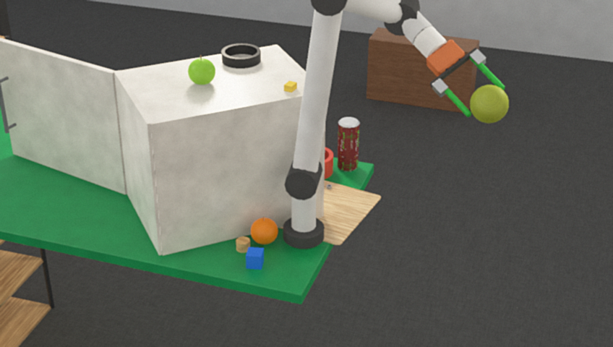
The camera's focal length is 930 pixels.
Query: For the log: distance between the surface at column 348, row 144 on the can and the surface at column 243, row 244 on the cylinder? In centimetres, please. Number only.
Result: 43
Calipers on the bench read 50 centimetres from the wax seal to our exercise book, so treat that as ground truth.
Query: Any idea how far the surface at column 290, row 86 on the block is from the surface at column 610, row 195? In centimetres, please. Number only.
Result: 248
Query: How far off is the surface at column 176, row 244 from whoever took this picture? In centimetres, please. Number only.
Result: 206
